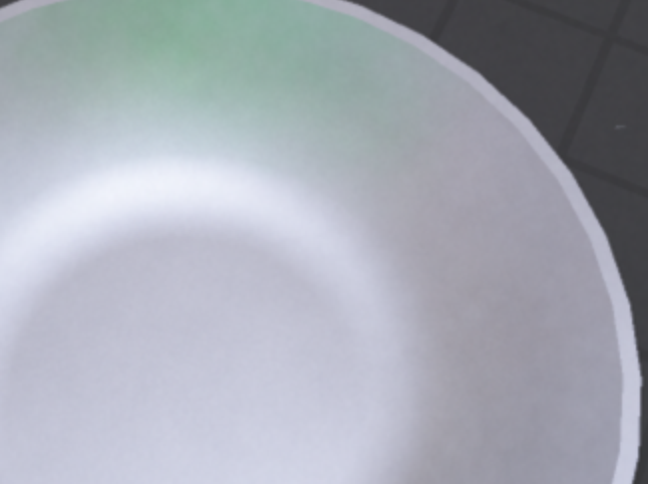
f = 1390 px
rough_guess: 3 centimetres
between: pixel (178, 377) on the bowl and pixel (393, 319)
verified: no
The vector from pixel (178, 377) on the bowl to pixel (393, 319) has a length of 4 centimetres.
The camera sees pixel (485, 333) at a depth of 27 centimetres.
